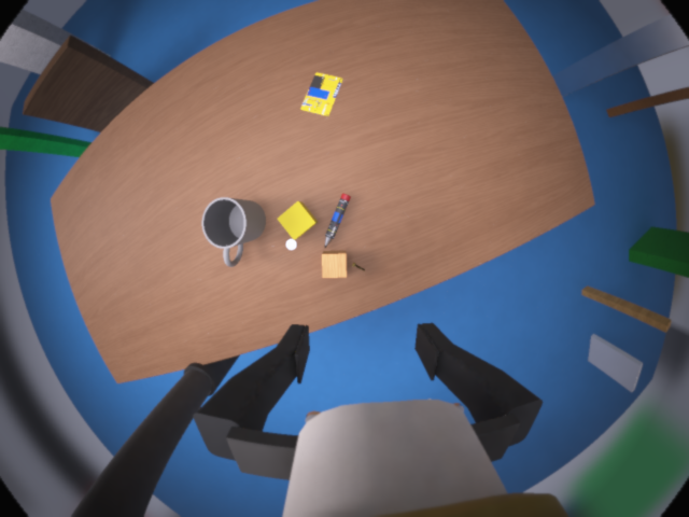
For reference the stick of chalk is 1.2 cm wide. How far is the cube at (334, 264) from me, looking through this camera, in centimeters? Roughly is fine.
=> 41
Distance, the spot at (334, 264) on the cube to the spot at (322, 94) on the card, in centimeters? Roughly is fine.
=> 31
